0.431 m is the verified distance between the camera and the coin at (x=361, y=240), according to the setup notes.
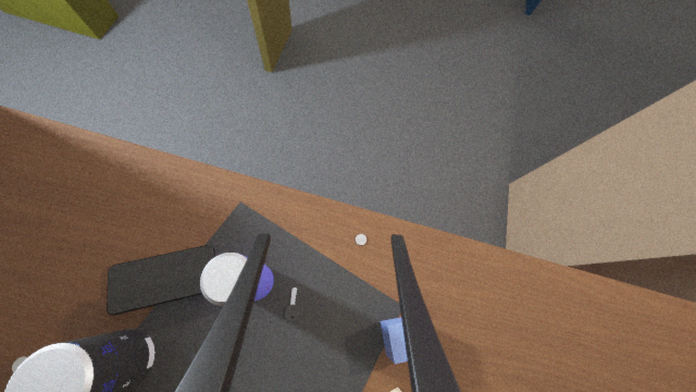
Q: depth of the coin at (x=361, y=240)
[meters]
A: 0.431 m.
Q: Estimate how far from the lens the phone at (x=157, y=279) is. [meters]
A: About 0.377 m.
